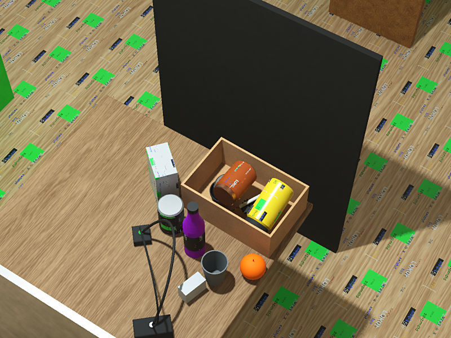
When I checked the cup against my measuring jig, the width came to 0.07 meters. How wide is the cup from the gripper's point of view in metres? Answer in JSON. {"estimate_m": 0.07}
